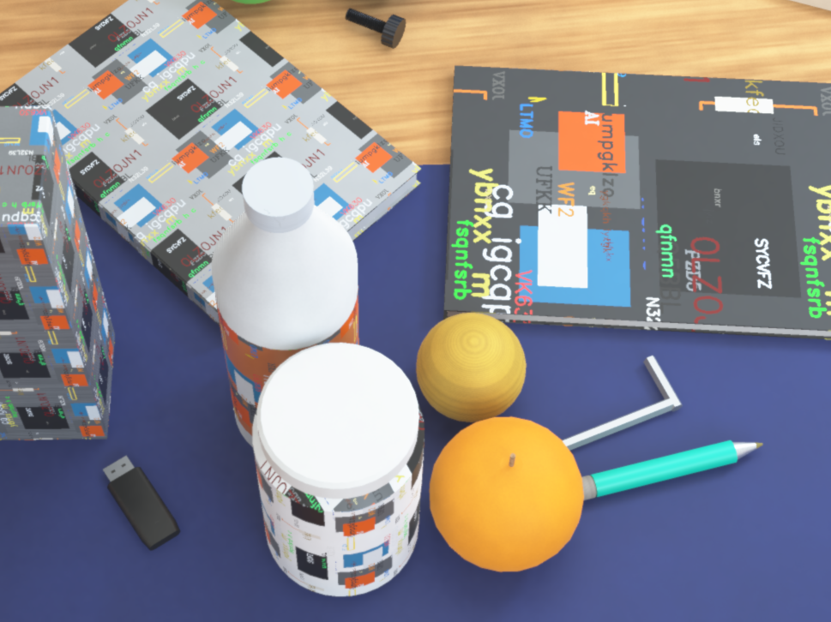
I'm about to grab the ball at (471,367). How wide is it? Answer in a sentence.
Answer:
The span of the ball at (471,367) from edge to edge is 55 millimeters.
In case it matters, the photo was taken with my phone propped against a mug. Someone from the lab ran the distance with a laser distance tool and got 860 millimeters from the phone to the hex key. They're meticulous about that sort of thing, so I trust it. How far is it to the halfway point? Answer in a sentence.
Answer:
It works out to 430 millimeters.
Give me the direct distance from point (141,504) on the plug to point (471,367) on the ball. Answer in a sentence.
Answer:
A string stretched from point (141,504) on the plug to point (471,367) on the ball would measure 182 millimeters.
